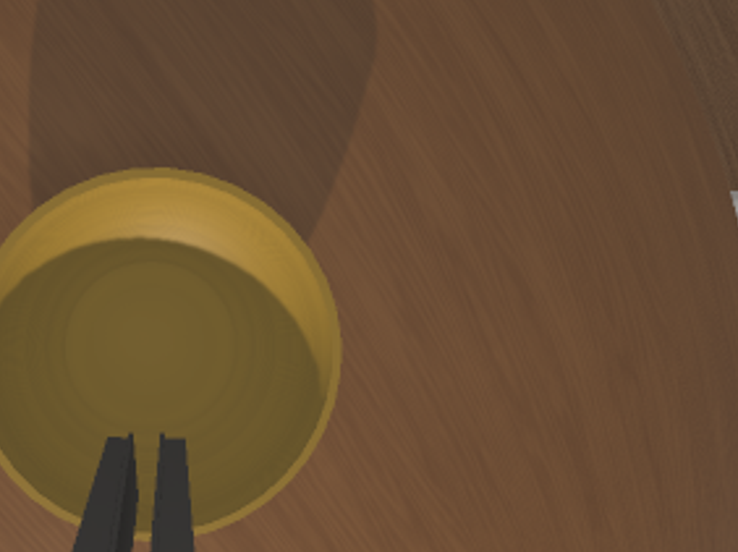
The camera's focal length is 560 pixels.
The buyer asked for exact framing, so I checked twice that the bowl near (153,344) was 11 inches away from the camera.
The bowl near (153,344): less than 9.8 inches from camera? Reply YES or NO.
NO
